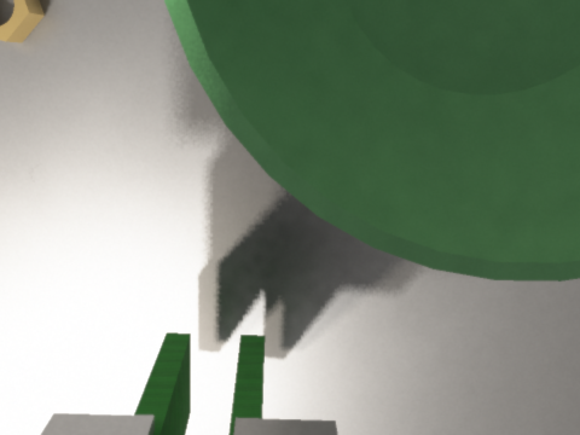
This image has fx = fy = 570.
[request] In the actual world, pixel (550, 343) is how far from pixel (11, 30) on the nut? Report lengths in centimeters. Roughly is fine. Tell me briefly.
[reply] 13 cm or so.
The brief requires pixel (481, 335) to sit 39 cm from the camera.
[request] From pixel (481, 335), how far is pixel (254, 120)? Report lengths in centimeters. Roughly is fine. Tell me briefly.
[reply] It comes to 8 cm.
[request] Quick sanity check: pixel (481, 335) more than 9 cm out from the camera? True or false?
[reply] True
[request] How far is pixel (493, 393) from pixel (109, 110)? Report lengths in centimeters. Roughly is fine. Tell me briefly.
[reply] Close to 11 cm.
